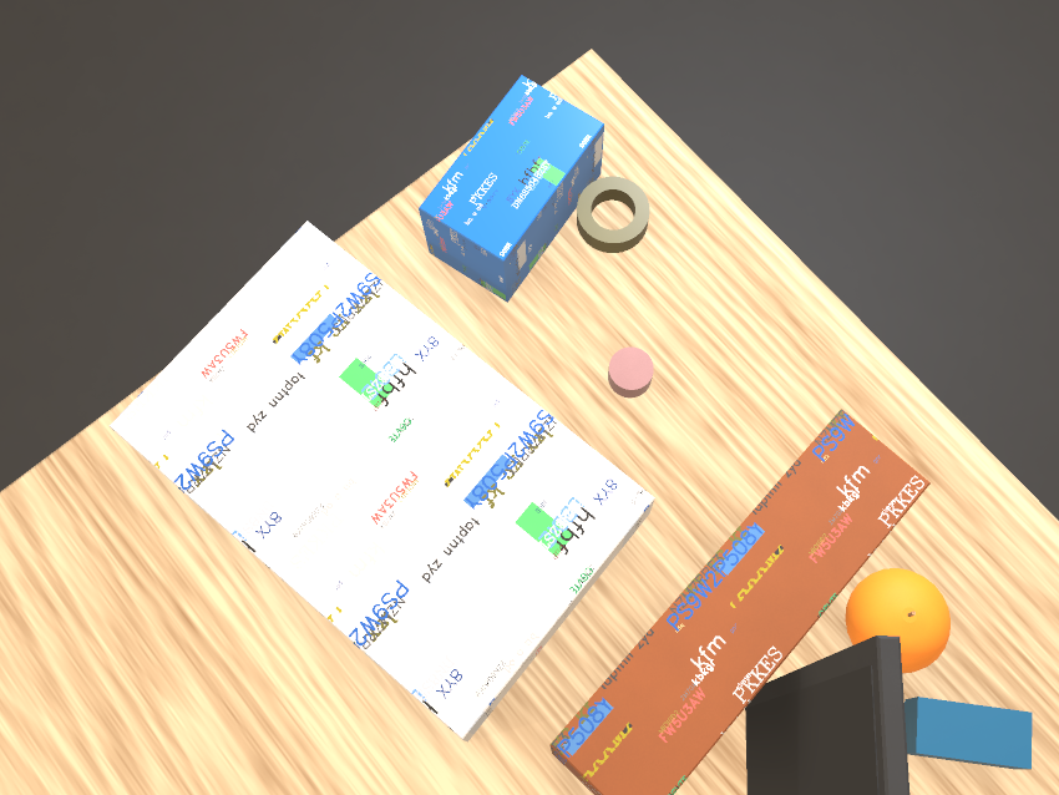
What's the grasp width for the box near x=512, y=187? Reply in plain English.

roughly 90 mm

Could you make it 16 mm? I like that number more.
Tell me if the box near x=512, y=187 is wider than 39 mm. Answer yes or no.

Yes

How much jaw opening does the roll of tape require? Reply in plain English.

That'd be about 51 mm.

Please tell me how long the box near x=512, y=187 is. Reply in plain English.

139 mm end to end.

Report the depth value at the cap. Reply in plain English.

About 888 mm from the camera.

